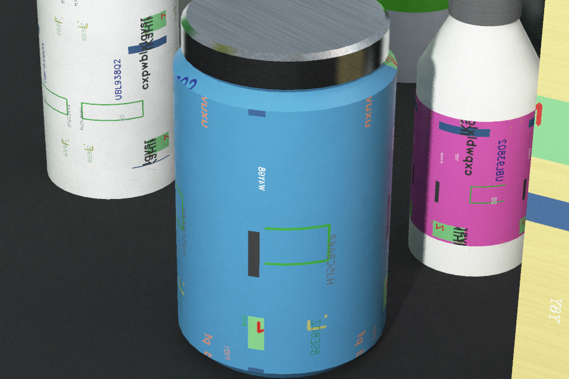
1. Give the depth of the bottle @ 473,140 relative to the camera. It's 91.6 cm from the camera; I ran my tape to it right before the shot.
From what you told me, 91.6 cm.
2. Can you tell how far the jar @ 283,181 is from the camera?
That's 80.6 cm.
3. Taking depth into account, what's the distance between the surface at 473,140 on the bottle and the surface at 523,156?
It comes to 3.3 cm.
